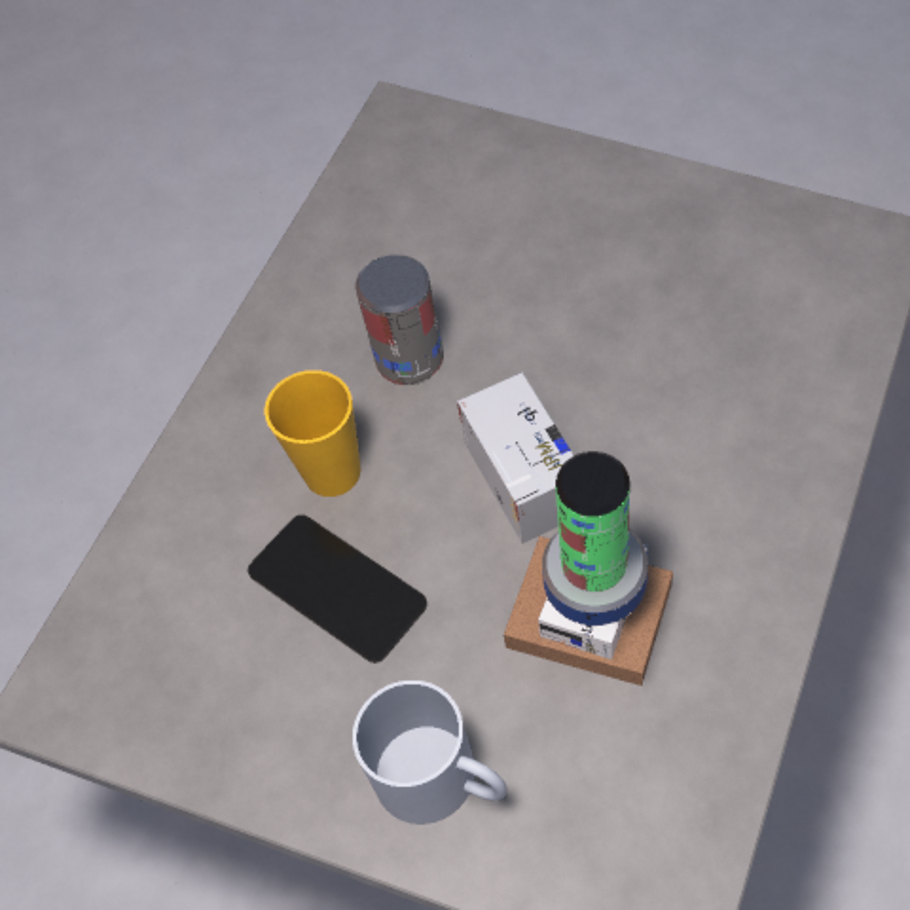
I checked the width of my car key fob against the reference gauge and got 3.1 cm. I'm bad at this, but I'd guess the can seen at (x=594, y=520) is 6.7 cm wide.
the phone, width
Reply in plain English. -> About 7.4 cm.
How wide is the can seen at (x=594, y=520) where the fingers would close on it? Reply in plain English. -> Around 5 cm, I'd say.
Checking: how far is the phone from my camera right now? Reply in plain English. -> 112.8 cm or so.
